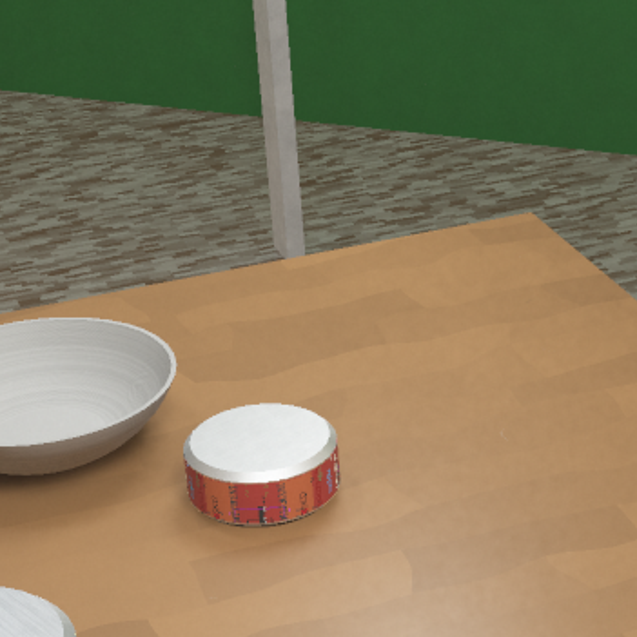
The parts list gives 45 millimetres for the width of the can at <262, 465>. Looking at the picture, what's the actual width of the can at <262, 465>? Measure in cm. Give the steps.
Actual size = 4.5 cm, as given
So the width is 4.5 cm.
